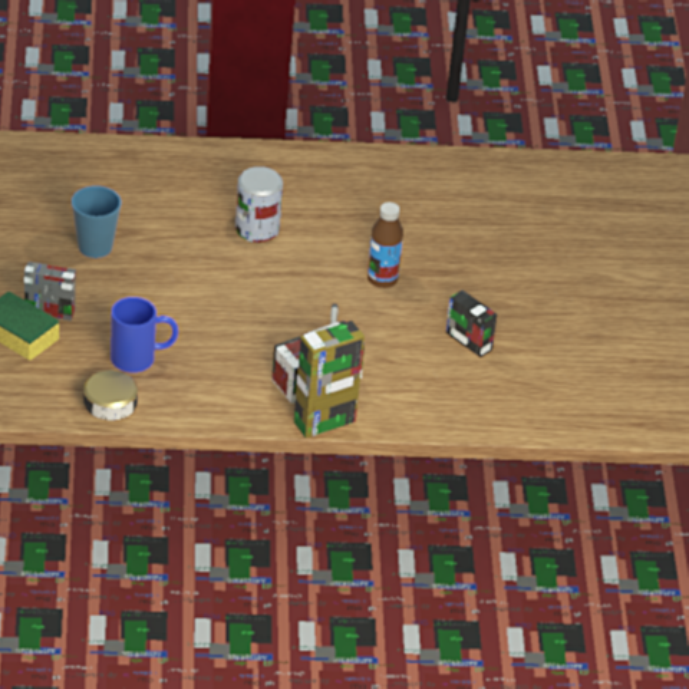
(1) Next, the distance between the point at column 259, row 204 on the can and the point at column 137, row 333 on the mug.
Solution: ~0.38 m
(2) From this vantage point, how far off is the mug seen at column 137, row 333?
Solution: ~4.9 m
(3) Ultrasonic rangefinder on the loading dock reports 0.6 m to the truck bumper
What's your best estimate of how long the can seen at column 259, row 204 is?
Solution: ~0.12 m
